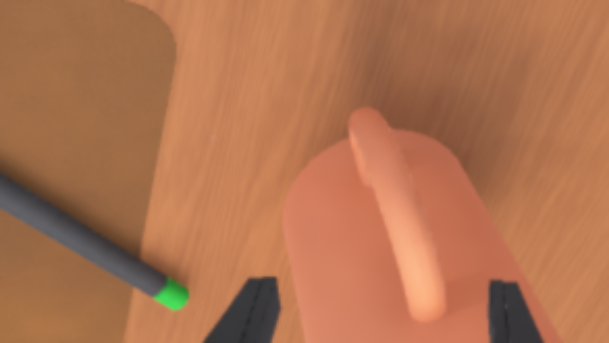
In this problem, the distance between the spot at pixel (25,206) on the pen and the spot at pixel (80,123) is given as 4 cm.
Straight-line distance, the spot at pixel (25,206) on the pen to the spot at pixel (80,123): 4 cm.
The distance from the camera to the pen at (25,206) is 31 cm.
